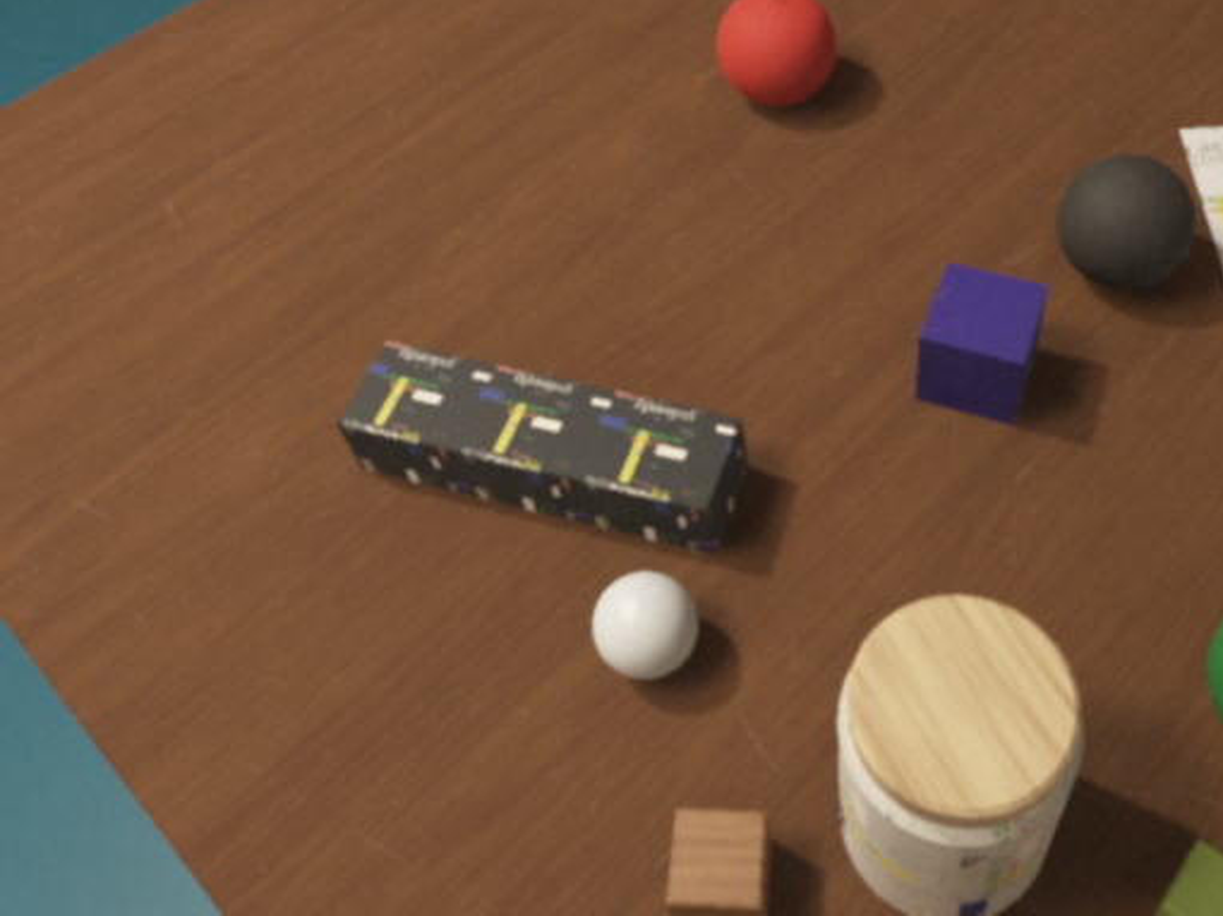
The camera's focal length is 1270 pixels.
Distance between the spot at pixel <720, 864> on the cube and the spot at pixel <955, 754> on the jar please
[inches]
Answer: Roughly 4.5 in.
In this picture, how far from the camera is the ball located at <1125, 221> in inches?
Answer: Roughly 23.4 in.
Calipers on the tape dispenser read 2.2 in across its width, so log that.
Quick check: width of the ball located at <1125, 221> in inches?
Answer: Roughly 2.5 in.
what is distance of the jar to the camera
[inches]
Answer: Roughly 15.1 in.
